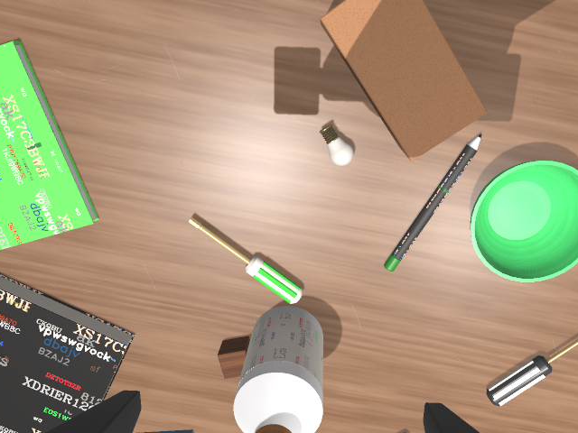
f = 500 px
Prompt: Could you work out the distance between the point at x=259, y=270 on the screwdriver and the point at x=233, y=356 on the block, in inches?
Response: 3.4 inches

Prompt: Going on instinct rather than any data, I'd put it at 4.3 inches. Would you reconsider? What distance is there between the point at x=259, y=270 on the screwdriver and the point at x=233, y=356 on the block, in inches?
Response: 3.4 inches

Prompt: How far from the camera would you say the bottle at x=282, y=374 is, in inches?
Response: 14.4 inches

